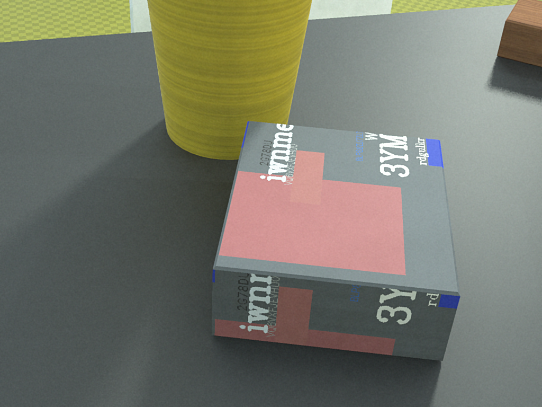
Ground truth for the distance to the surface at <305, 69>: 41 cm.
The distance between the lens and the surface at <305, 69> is 41 cm.
